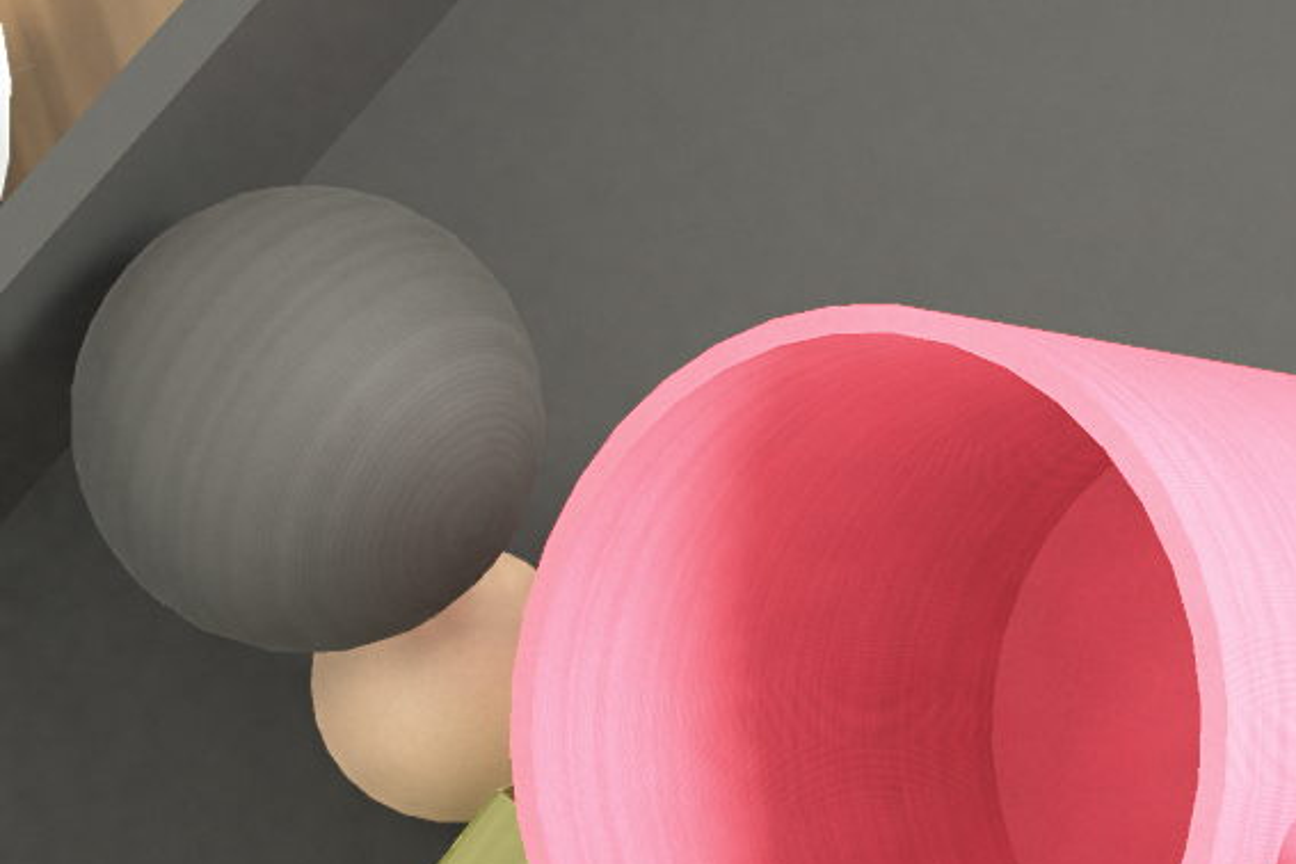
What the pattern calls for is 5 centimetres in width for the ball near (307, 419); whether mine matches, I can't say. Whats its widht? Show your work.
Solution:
Distance ≈ 51.7 cm
Edge pixels: (72, 418), (542, 418)
Size in pixels = 542 - 72 = 470 px
Focal length ≈ 3930 px
Physical size = distance · size in pixels / focal length = 51.7 · 470 / 3930 = 6.2 cm
